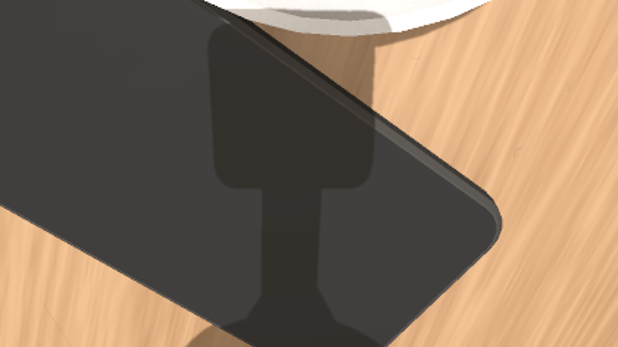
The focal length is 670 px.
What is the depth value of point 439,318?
about 19.8 cm
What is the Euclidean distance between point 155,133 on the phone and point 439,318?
about 10 cm
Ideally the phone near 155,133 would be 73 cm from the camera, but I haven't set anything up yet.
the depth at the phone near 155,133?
about 15.9 cm
